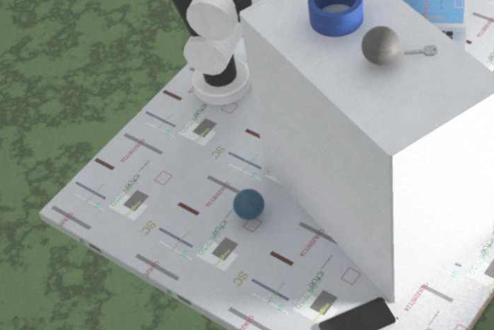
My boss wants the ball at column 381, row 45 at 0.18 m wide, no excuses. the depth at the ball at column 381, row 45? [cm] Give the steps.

Actual size ≈ 6.5 cm
Edge pixels: (361, 45), (400, 45)
Apparent size = 400 - 361 = 39 px
Focal length ≈ 1010 px
Distance from the camera = focal length · actual size / apparent size = 1010 · 6.5 / 39 = 168.3 cm
